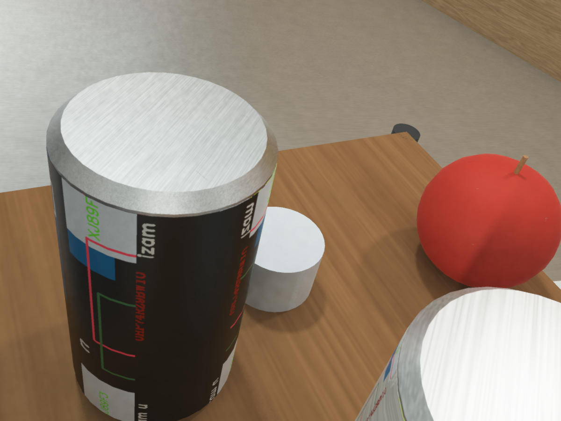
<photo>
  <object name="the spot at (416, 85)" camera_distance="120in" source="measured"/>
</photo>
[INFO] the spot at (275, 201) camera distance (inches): 15
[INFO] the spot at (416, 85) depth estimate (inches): 120
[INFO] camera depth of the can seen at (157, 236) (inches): 7
